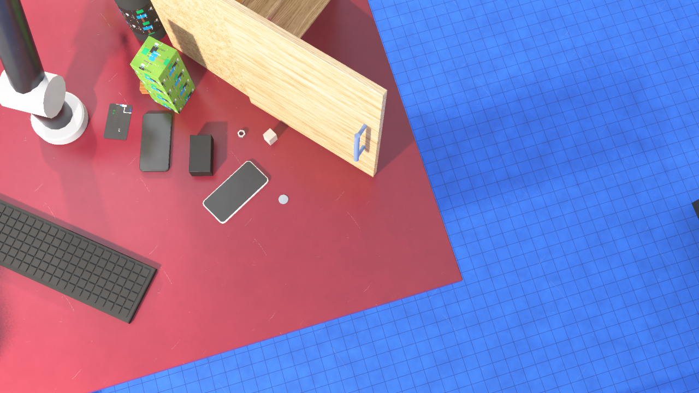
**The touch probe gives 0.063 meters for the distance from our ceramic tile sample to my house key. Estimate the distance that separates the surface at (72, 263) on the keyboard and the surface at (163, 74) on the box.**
0.46 meters

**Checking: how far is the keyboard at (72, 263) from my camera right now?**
1.63 meters

